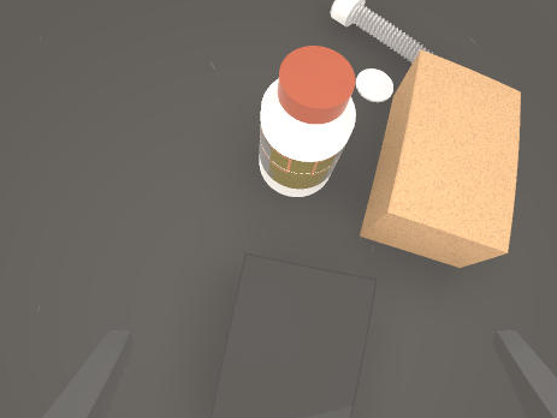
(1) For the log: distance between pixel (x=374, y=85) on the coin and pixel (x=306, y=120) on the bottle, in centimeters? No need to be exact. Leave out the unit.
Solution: 12
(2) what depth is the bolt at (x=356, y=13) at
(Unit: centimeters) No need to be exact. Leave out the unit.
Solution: 25
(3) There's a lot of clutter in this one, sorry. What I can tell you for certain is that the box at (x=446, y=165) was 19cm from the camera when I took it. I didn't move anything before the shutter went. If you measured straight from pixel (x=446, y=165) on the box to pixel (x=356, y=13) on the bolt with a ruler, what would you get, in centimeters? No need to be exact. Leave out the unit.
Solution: 14
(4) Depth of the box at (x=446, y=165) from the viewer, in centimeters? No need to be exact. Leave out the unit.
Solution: 19
